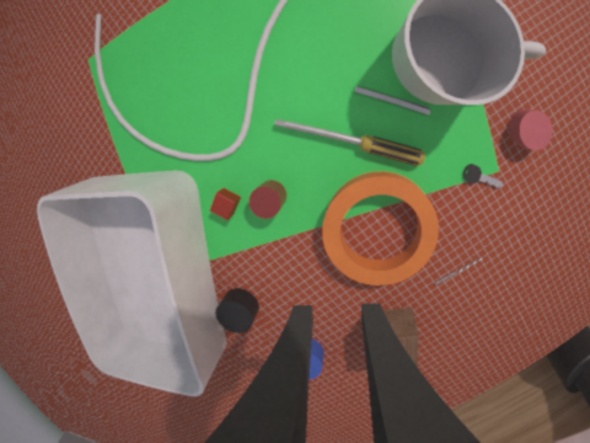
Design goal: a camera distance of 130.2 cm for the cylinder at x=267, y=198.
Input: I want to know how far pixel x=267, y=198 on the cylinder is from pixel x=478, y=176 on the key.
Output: I'd say 20.1 cm.
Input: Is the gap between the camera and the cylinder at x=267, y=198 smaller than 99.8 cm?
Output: yes
